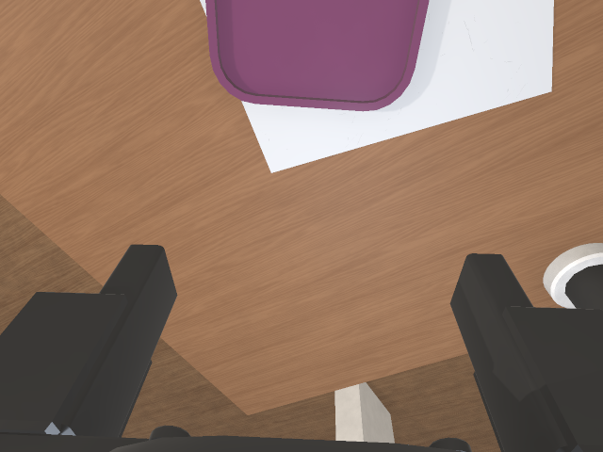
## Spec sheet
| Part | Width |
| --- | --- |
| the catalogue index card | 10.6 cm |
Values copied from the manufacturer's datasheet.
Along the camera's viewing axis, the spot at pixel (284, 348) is 56.6 cm out.
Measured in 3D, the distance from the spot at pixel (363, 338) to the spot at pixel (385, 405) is 156.3 cm.
